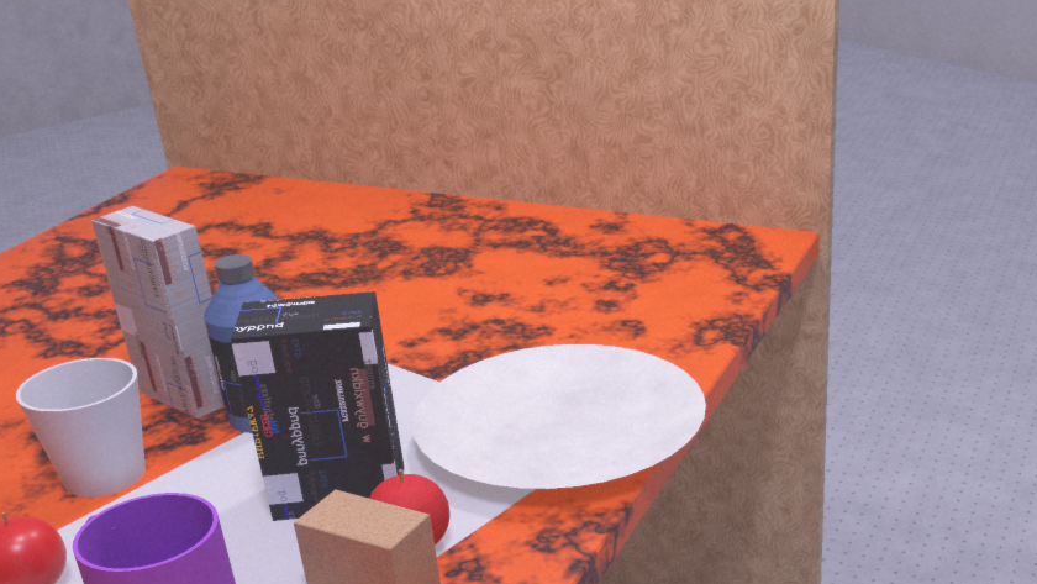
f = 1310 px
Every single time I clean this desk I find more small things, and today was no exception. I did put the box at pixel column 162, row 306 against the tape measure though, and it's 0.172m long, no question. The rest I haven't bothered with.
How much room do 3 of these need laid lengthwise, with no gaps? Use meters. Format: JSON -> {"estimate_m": 0.516}
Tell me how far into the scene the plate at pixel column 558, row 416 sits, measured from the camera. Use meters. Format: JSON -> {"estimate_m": 1.059}
